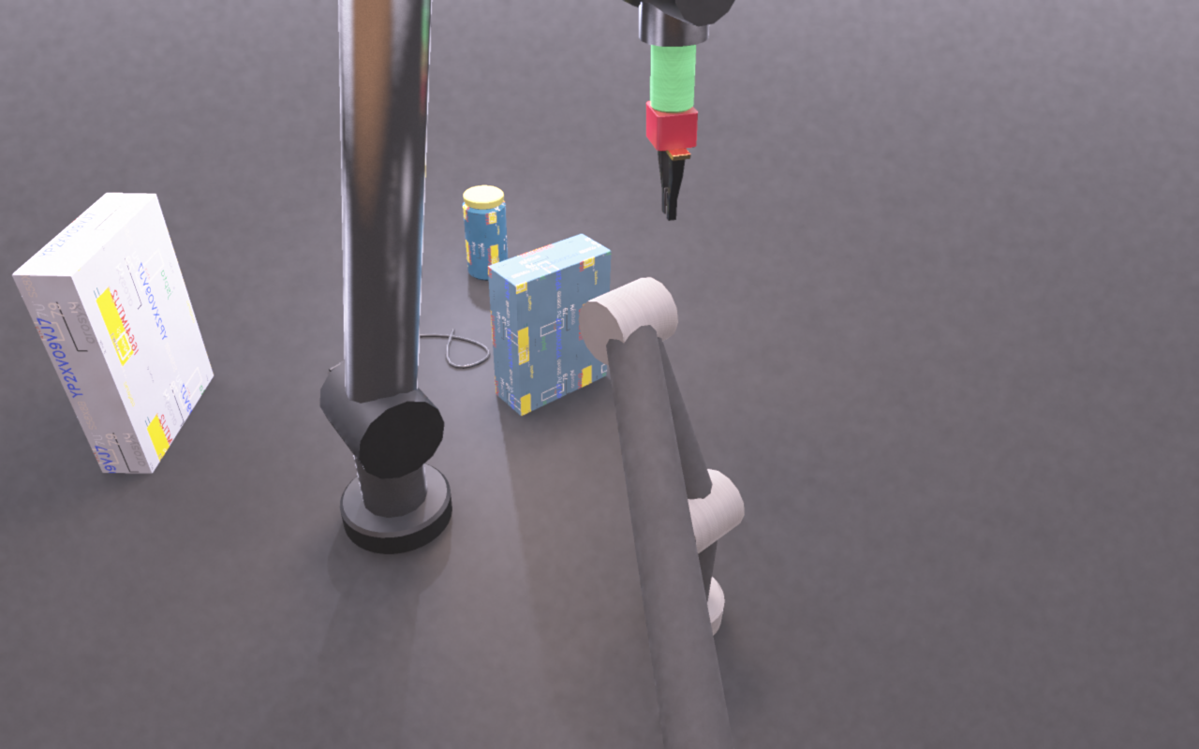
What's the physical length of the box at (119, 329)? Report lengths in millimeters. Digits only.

292

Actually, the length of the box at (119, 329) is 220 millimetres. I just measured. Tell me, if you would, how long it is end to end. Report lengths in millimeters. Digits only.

220

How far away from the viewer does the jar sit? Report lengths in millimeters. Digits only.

1022

